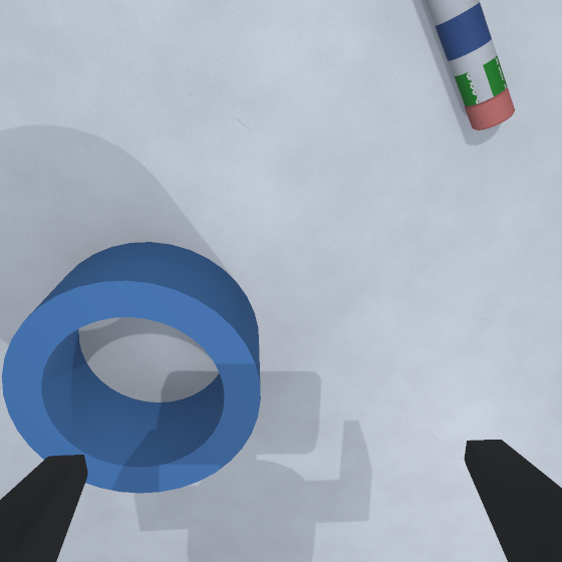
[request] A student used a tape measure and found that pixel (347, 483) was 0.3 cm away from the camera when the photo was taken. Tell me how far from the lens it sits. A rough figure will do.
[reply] About 0.3 m, going by the photo. Is 0.3 cm a typo?
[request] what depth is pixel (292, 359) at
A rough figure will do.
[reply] 0.26 m, roughly.
